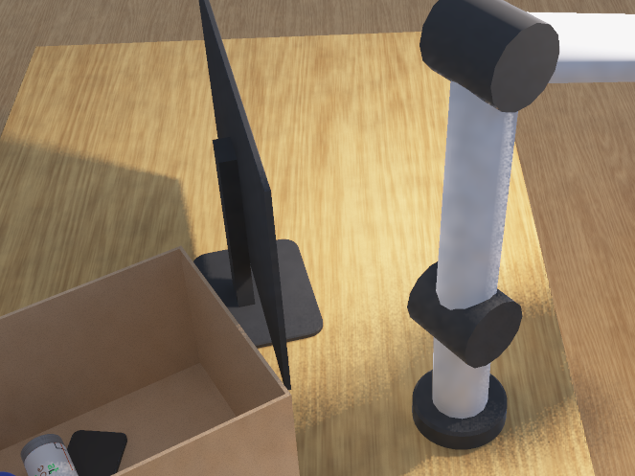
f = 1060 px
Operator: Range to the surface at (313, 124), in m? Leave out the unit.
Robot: 1.966
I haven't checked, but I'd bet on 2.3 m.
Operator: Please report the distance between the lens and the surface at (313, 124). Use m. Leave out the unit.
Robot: 1.966
